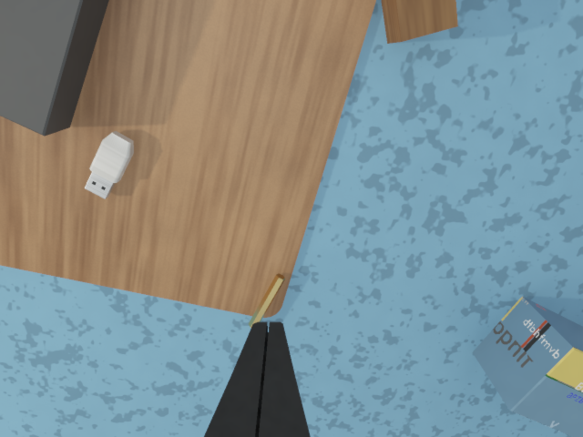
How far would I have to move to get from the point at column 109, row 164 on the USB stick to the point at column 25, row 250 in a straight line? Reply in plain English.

About 8.4 cm.

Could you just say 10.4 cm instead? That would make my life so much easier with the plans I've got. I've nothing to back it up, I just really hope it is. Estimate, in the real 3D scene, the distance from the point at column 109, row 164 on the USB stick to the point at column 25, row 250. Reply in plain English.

Looks like 8.4 cm.

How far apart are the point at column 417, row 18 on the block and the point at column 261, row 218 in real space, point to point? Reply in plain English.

It comes to 12.7 cm.

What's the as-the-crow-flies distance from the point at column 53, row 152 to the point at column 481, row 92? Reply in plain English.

About 23 cm, straight-line.

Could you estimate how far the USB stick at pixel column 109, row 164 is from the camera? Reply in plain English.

Close to 20.1 cm.

